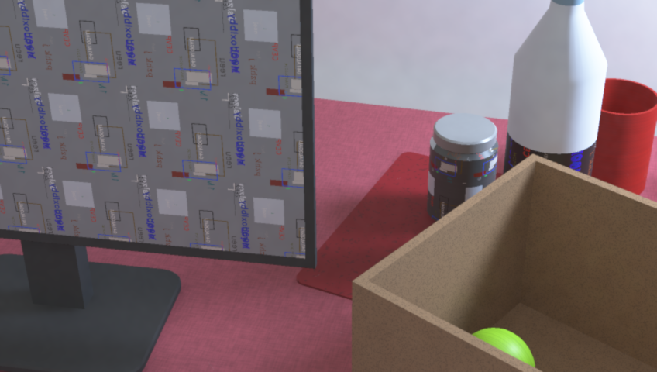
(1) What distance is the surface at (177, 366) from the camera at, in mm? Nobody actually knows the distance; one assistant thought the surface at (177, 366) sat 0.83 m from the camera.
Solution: 1019 millimeters
